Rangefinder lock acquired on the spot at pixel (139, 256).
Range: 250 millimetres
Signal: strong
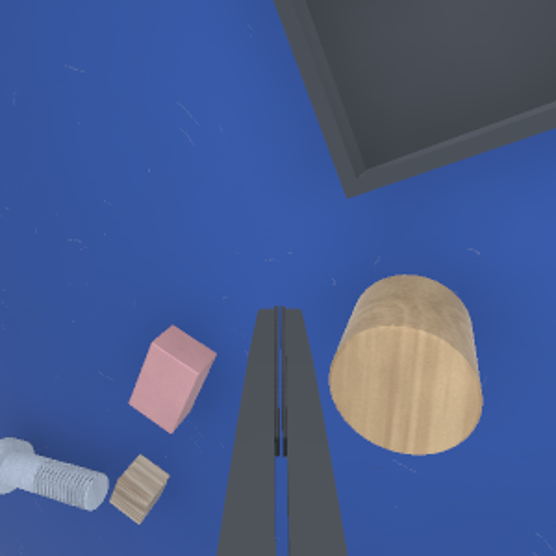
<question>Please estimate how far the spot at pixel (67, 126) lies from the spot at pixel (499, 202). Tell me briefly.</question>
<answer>Straight line: 227 millimetres.</answer>
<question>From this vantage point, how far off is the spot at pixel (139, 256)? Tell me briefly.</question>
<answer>It's 250 millimetres away.</answer>
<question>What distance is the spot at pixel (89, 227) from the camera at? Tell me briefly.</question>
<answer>The camera is 255 millimetres from the spot at pixel (89, 227).</answer>
